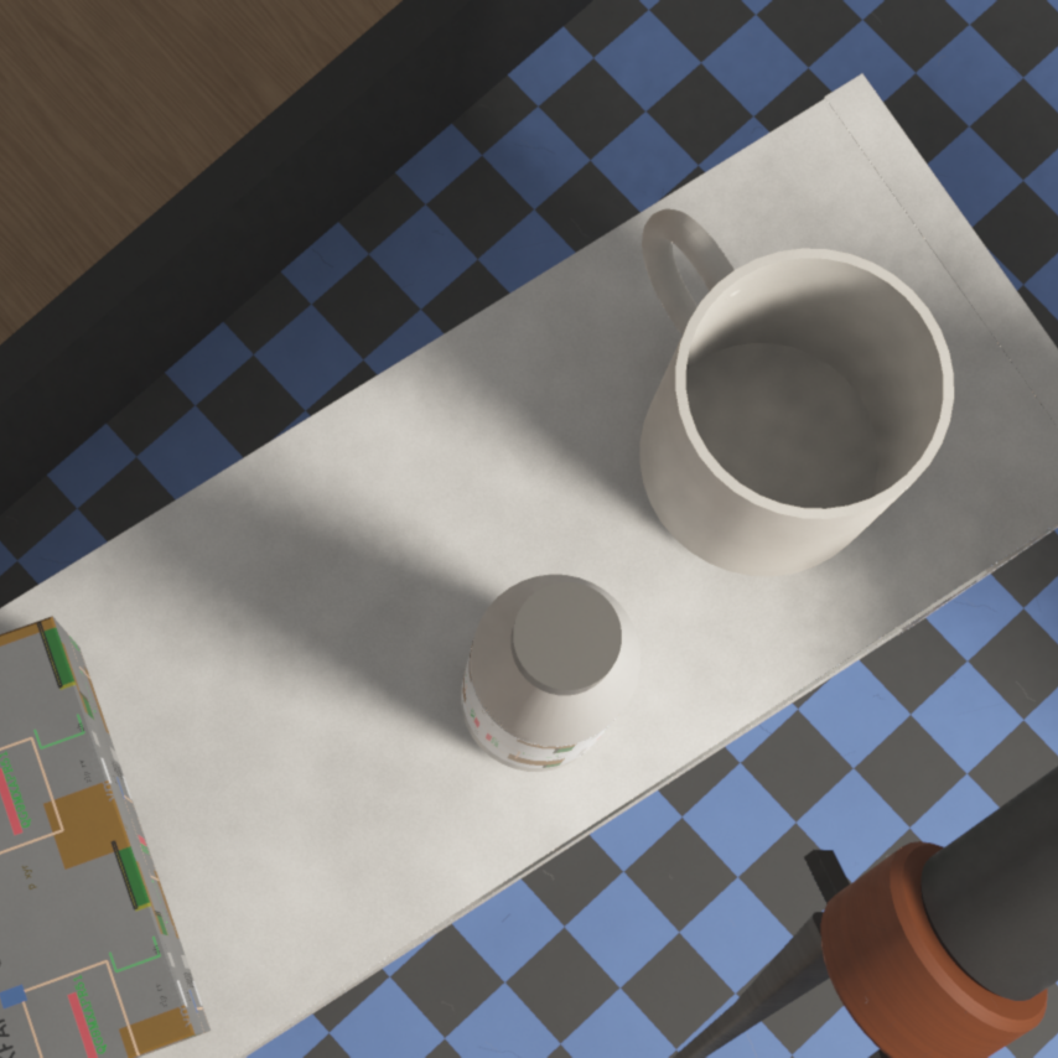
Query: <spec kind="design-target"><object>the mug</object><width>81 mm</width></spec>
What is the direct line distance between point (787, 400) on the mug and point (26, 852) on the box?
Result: ~297 mm
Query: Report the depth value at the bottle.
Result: ~669 mm
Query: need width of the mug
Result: ~89 mm
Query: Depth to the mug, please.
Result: ~828 mm
